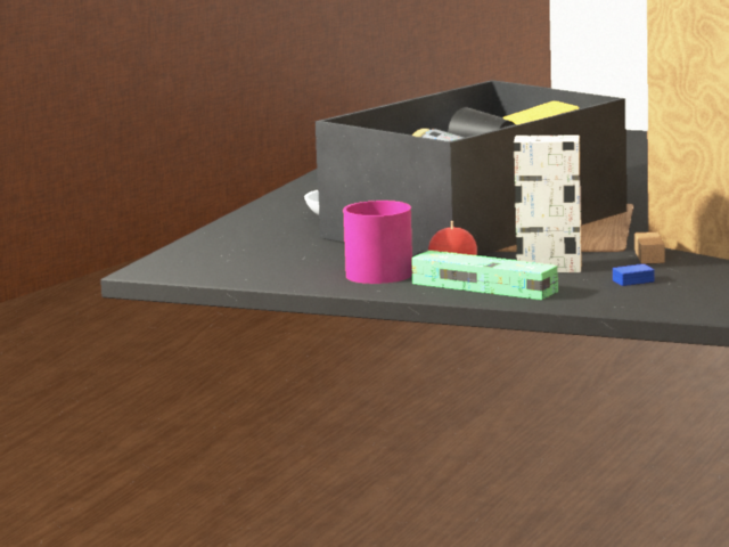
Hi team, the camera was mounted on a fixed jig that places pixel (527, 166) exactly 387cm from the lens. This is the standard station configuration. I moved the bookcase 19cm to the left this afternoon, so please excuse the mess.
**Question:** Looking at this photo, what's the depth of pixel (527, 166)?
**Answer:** Based on your figure, 387cm.

